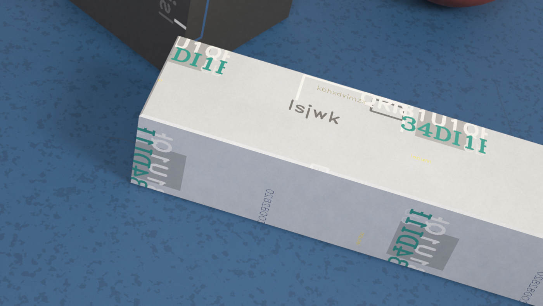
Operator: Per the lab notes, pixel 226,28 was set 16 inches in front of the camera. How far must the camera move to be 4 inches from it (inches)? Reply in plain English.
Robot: Going by the figure you gave, it's 12 inches.
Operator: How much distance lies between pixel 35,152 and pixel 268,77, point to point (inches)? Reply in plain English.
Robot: 3.6 inches
